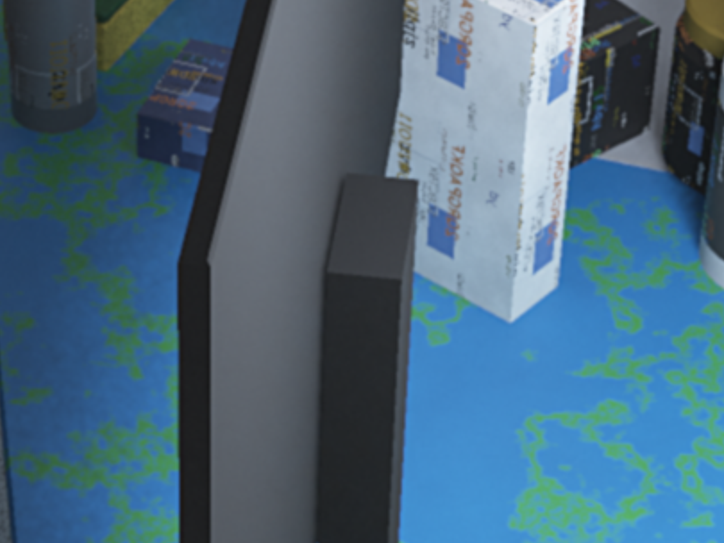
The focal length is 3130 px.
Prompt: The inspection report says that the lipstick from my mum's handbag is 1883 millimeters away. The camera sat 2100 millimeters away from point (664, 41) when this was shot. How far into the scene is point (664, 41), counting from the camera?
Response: 2100 millimeters

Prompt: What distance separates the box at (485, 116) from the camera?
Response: approx. 1793 millimeters

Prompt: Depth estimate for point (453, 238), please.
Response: approx. 1863 millimeters

